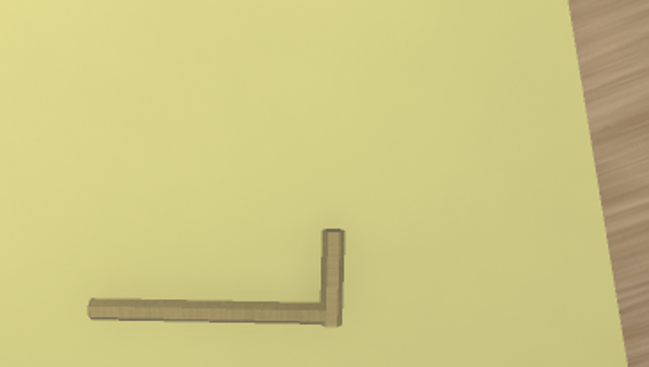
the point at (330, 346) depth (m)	0.28
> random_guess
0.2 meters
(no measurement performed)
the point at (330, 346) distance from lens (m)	0.28
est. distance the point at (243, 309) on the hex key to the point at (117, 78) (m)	0.08
